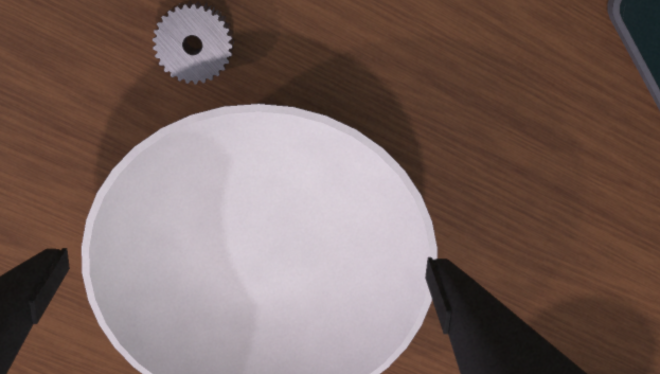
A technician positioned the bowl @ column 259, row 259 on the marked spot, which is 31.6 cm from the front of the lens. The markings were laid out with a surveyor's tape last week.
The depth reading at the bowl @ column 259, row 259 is 31.6 cm.
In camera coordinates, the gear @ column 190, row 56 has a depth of 26.7 cm.
